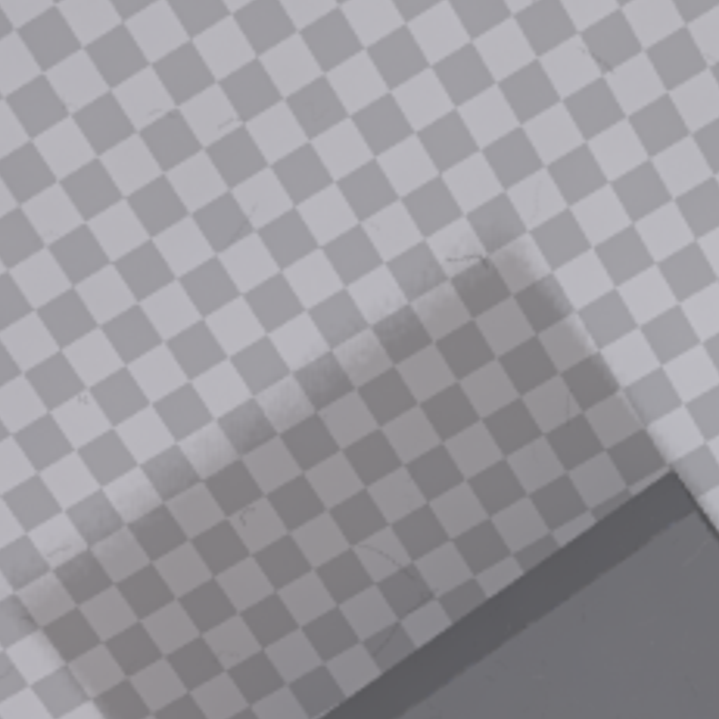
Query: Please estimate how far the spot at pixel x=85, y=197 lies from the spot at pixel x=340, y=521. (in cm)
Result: 7.6
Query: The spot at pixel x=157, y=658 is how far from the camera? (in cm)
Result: 24.2
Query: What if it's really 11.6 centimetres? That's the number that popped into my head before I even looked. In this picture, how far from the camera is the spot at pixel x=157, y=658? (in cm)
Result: 24.2
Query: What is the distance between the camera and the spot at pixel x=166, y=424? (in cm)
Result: 23.4
